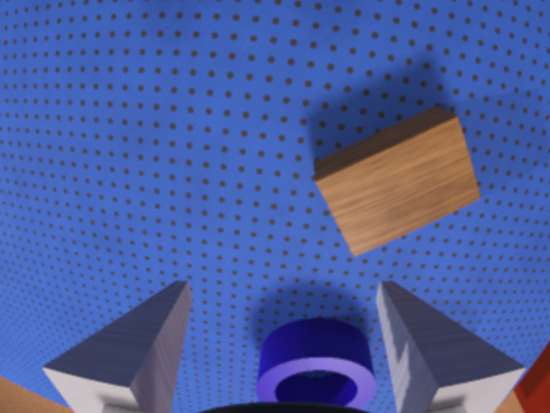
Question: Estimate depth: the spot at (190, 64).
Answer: Approximately 214 millimetres.

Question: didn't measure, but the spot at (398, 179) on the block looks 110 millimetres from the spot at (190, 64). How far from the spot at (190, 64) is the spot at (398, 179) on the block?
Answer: Approximately 157 millimetres.

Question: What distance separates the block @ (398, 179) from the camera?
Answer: Around 199 millimetres.

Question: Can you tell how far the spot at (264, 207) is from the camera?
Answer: Estimated at 256 millimetres.

